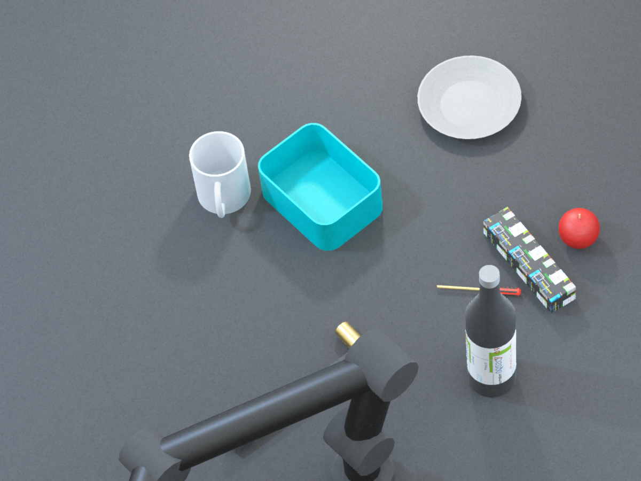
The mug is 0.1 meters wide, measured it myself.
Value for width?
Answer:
0.1 meters
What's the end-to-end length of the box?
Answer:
0.2 meters
